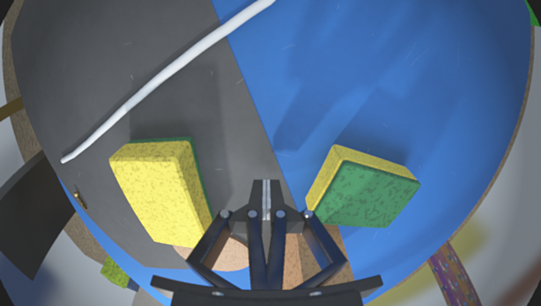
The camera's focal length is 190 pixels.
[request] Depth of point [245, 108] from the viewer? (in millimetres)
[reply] The depth of point [245, 108] is 114 mm.
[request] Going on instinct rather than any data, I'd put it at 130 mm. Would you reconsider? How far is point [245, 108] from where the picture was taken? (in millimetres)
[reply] The depth of point [245, 108] is 114 mm.
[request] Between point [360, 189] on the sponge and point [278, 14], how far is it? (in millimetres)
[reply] The Euclidean distance from point [360, 189] on the sponge to point [278, 14] measures 122 mm.
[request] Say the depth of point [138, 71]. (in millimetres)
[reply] In camera coordinates, point [138, 71] has a depth of 96 mm.
